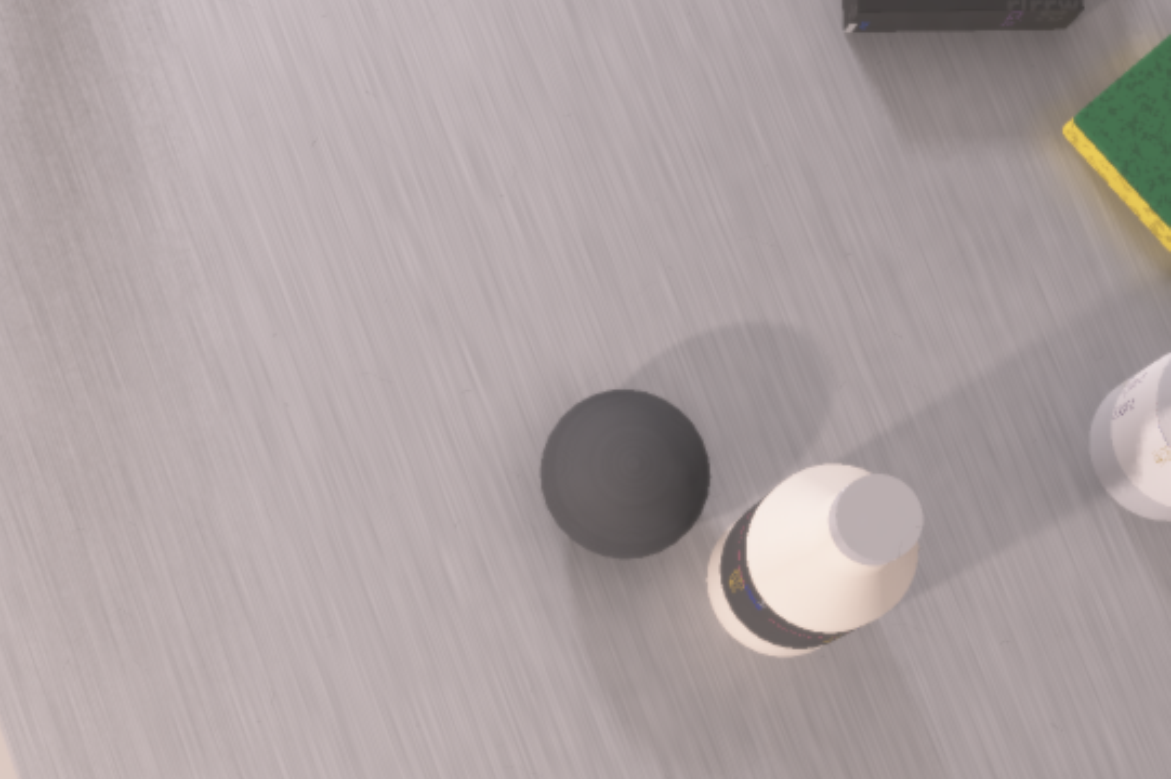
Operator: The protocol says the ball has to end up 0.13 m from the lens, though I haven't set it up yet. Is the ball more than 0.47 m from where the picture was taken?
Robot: Yes.
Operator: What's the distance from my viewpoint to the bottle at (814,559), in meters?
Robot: 1.43 m.
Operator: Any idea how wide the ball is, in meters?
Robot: 0.07 m.
